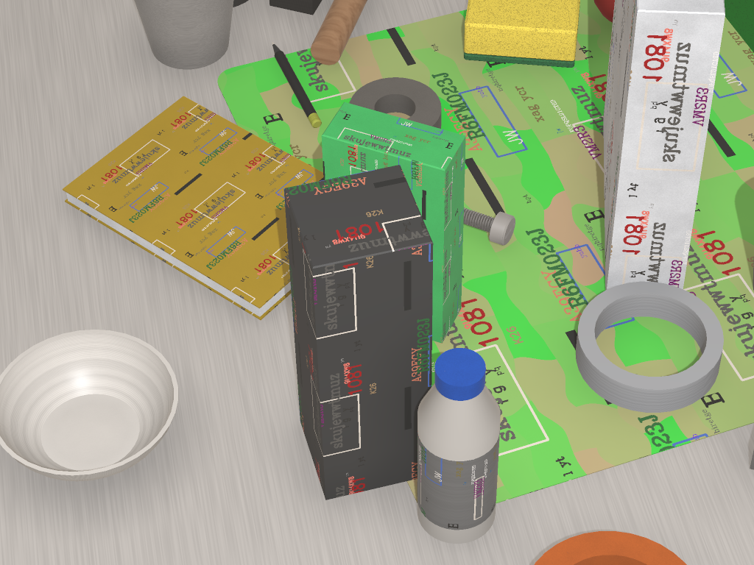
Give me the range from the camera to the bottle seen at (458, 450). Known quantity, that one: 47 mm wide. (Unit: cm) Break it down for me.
Physical size = 4.7 cm (from the question)
Opposite edges: (417, 445), (498, 445)
Size in pixels = 498 - 417 = 81 px
Focal length: about 1870 px
Depth = focal length * physical size / size in pixels = 1870 * 4.7 / 81 = 108.5 cm
